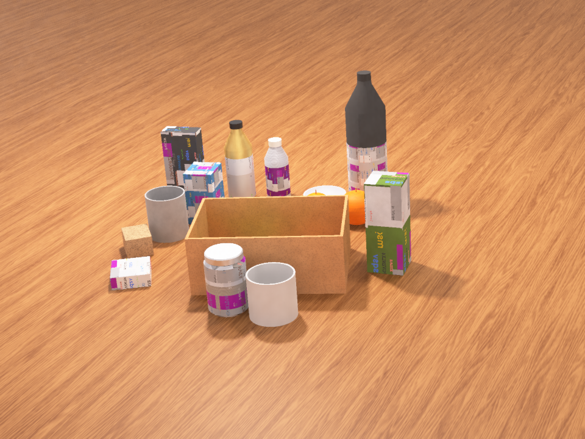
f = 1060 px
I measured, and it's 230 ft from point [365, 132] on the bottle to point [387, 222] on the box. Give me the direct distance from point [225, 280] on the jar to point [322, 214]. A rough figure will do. approx. 1 ft
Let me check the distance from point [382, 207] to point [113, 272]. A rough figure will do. approx. 2 ft
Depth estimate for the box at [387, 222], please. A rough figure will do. approx. 7 ft
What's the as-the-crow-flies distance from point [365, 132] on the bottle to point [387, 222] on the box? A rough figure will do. 230 ft can't be right. It looks like about 1 ft.
